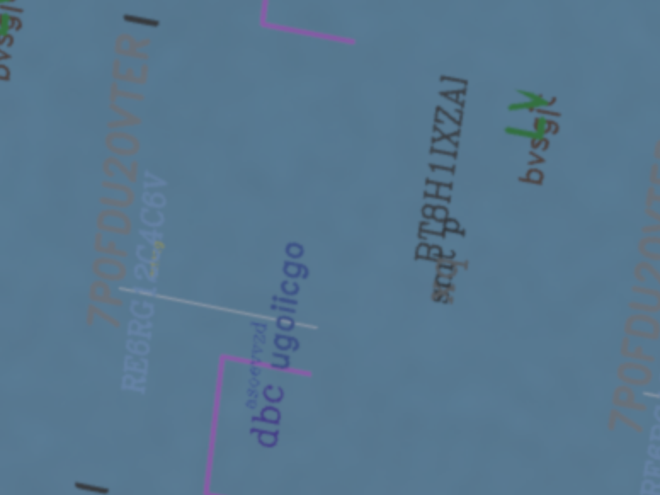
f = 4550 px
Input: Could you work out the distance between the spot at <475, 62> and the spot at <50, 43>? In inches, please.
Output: 2.3 inches
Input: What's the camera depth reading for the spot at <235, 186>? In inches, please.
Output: 24.6 inches
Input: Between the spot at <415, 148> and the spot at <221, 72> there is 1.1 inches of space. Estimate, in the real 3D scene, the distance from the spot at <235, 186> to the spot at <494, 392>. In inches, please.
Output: 1.8 inches
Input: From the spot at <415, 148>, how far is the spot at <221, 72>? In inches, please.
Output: 1.1 inches
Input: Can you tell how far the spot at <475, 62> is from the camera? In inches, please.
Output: 23.7 inches
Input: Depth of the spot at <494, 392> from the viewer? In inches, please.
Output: 24.6 inches
